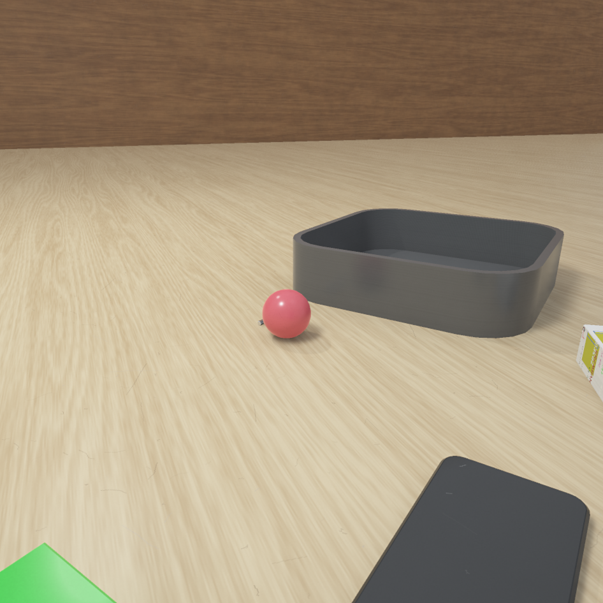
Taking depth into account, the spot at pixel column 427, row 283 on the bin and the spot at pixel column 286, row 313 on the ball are 12 centimeters apart.
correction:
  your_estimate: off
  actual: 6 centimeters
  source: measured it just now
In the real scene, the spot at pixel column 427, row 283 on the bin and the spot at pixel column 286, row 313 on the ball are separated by 6 centimeters, point to point.
